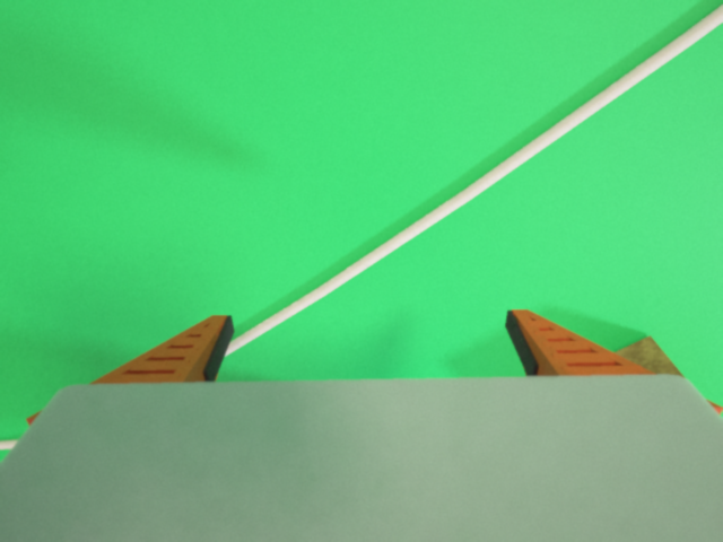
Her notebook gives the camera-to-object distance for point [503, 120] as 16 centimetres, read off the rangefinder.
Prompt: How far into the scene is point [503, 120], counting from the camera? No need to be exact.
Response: 16 centimetres.

